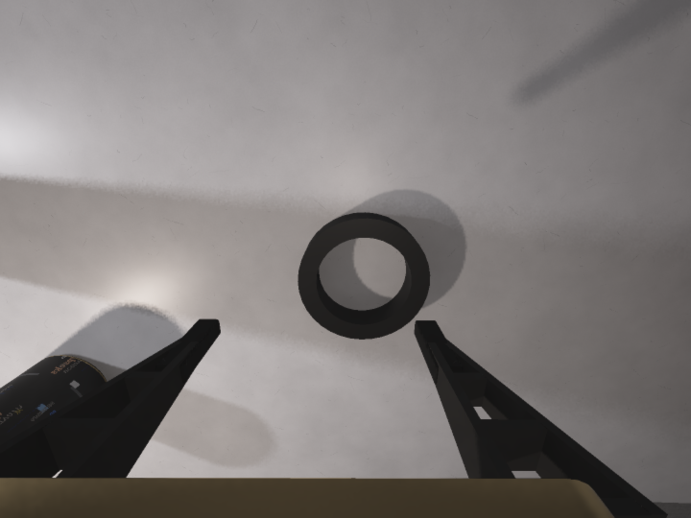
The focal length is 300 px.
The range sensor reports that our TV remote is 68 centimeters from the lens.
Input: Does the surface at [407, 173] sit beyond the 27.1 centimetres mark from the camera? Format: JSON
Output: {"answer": false}
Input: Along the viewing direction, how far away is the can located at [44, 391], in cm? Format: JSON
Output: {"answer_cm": 25.1}
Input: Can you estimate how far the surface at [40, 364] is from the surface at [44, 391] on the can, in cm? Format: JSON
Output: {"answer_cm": 3.8}
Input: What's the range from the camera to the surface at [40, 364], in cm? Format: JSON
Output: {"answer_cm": 27.4}
